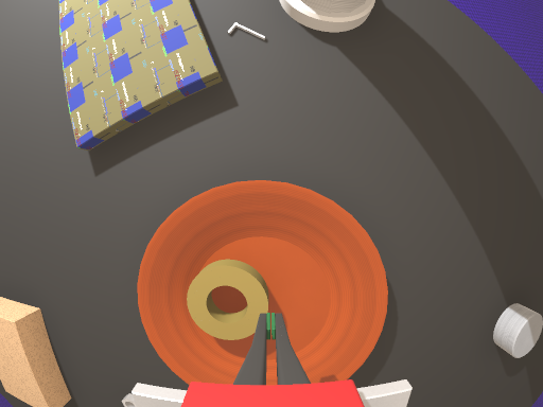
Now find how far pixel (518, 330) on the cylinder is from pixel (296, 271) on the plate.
Approx. 0.253 metres
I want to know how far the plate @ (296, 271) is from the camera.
Approx. 0.216 metres
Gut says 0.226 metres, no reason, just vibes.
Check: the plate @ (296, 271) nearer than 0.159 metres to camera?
No
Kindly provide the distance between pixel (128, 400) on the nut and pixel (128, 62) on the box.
Approx. 0.339 metres
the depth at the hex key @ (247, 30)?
Approx. 0.207 metres
